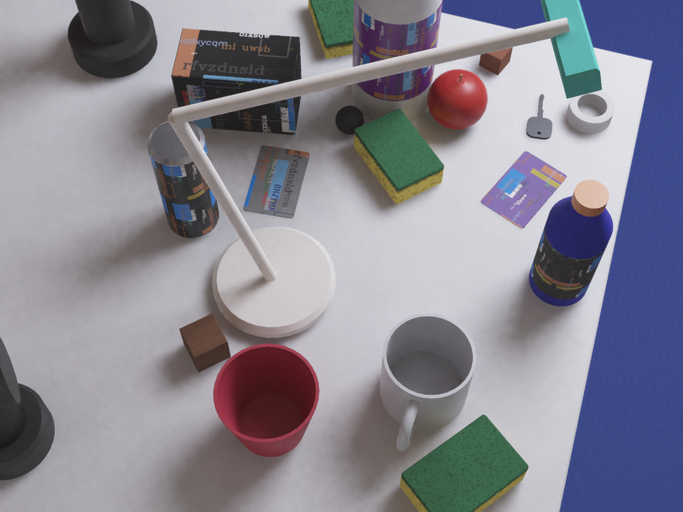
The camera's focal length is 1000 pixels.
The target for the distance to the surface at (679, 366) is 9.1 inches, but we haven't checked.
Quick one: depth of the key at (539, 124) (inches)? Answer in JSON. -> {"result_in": 42.9}
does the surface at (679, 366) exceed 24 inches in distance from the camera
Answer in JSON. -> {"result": true}
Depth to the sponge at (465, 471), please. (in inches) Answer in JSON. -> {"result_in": 33.9}
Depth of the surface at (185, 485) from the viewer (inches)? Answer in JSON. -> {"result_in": 34.9}
